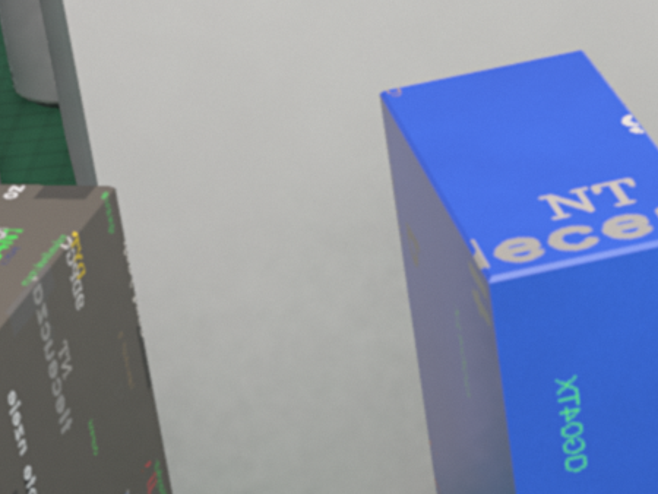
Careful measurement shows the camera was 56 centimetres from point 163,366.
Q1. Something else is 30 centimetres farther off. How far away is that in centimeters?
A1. 86

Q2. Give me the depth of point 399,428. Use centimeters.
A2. 57

